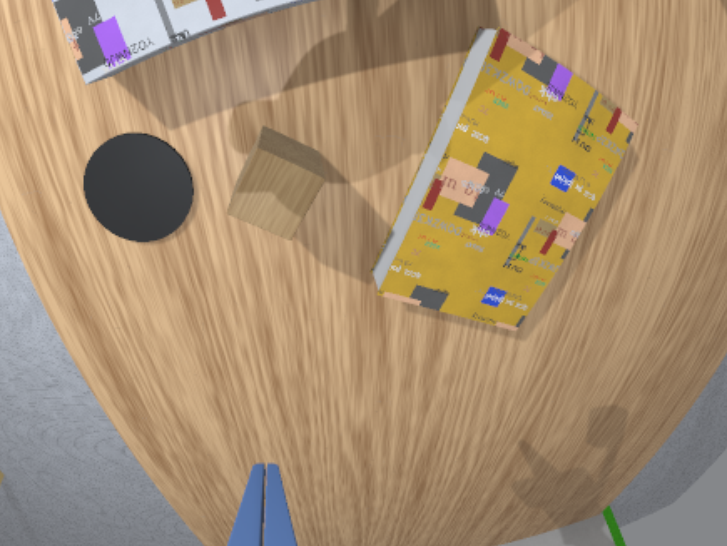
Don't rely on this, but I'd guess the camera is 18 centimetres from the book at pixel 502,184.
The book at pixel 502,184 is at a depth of 30 centimetres.
